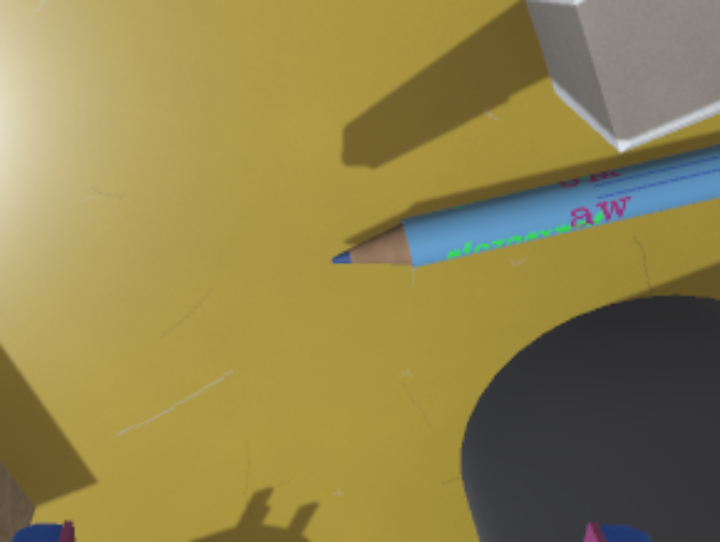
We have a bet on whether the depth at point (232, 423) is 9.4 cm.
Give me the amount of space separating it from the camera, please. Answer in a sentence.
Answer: The camera is 20.8 cm from point (232, 423).
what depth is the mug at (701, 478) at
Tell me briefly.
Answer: Roughly 15.5 cm.
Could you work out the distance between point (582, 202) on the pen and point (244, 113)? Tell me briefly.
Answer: Roughly 7.2 cm.
